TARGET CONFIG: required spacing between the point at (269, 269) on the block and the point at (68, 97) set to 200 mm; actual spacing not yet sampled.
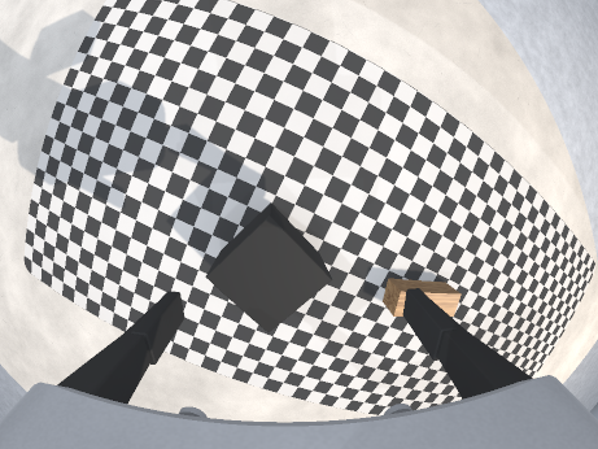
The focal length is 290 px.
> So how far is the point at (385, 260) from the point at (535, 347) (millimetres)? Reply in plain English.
A straight line from the point at (385, 260) to the point at (535, 347) would be 260 mm long.
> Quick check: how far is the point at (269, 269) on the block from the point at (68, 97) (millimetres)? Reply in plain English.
The point at (269, 269) on the block and the point at (68, 97) are 198 mm apart.
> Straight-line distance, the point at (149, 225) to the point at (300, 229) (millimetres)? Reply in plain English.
The straight-line distance between the point at (149, 225) and the point at (300, 229) is 104 mm.
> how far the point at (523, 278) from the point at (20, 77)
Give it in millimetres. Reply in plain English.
From the point at (523, 278) to the point at (20, 77) it is 499 mm.
